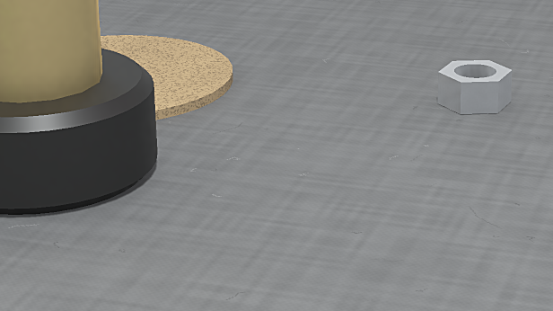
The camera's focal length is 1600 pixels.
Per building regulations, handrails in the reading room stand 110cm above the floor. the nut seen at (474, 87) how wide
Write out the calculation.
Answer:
Distance ~ 63.5 cm
Endpoints: (438, 87), (511, 87)
Apparent size = 511 - 438 = 73 px
Real size = distance * apparent size / focal length = 63.5 * 73 / 1600 = 2.9 cm
